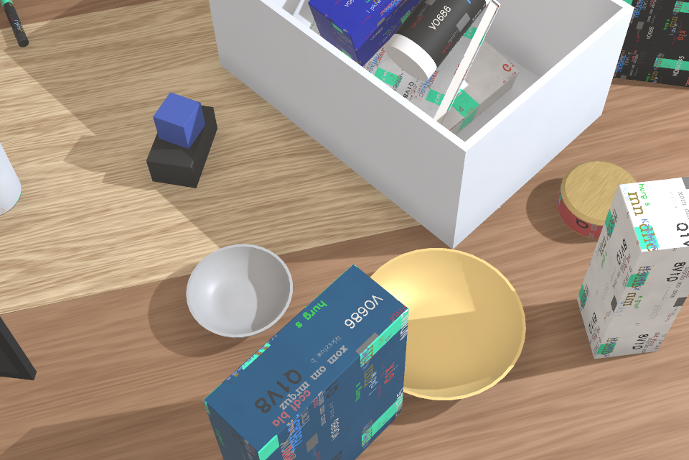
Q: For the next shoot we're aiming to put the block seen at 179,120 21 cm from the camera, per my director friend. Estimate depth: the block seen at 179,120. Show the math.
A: Real span ≈ 5.4 cm
Edges: (156, 112), (202, 128)
Span in pixels = √((202 − 156)² + (128 − 112)²) = 49 px
Focal length ≈ 980 px
Depth = focal length × real span ÷ span in pixels = 980 × 5.4 ÷ 49 = 108.0 cm
